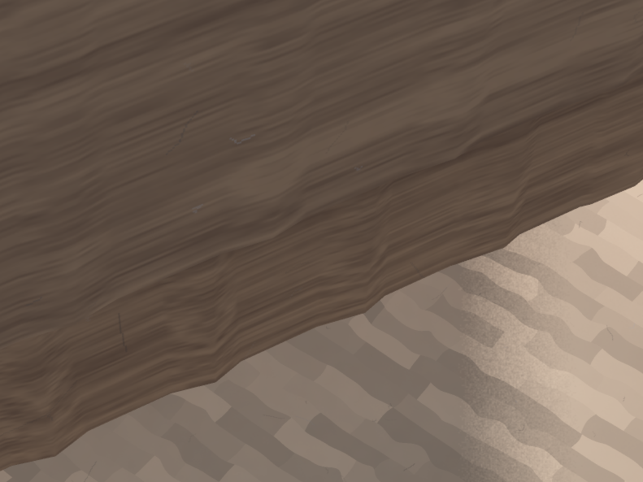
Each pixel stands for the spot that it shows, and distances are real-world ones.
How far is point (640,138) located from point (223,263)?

159 mm

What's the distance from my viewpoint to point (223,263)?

503 mm

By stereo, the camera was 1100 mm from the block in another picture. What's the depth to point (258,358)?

711 mm

